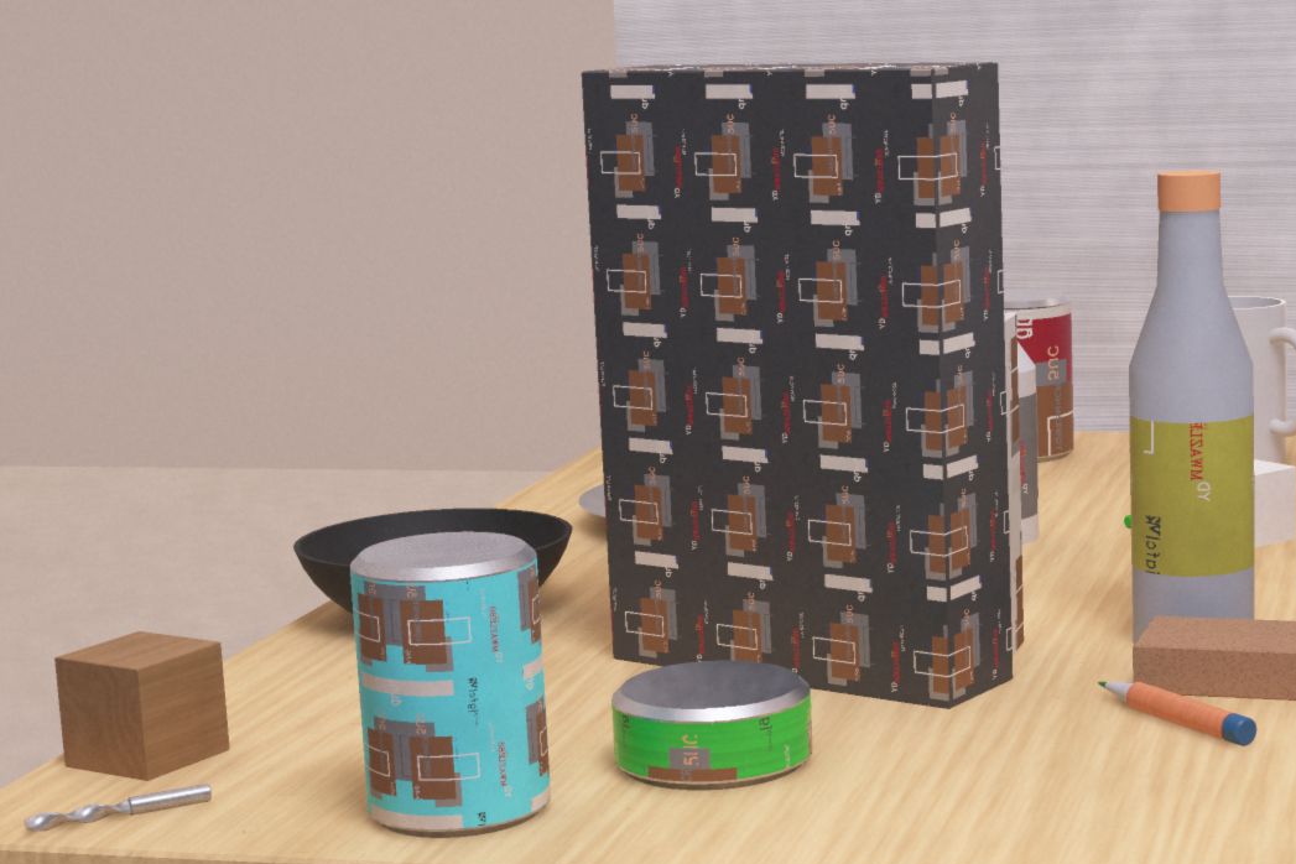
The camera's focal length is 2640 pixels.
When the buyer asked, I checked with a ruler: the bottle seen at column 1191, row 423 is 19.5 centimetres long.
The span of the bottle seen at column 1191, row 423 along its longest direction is 19.5 centimetres.
